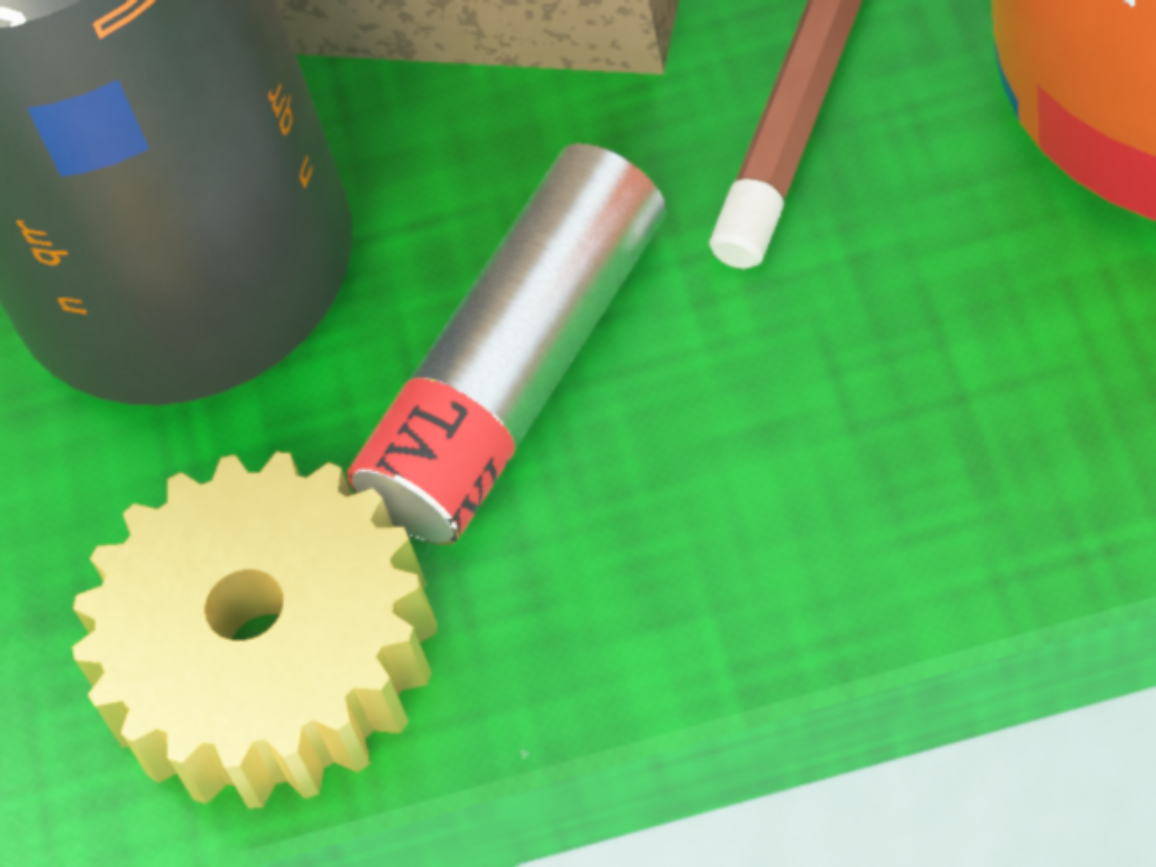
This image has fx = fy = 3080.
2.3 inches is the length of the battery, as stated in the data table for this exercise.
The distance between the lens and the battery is 15.9 inches.
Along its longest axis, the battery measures 2.3 inches.
